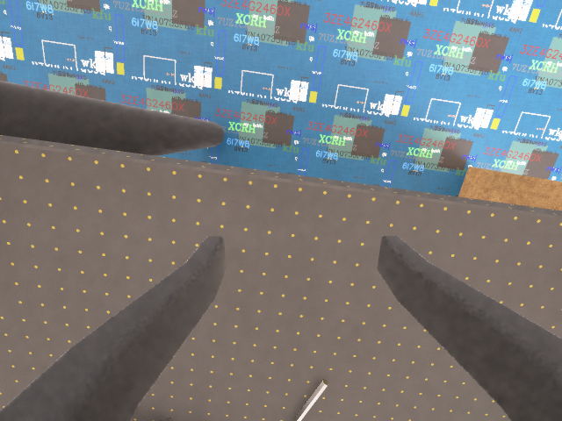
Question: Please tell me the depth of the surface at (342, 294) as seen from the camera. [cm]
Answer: 19.6 cm.

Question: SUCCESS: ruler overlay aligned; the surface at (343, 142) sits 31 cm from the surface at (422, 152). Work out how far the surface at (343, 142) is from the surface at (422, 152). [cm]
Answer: It comes to 31 cm.

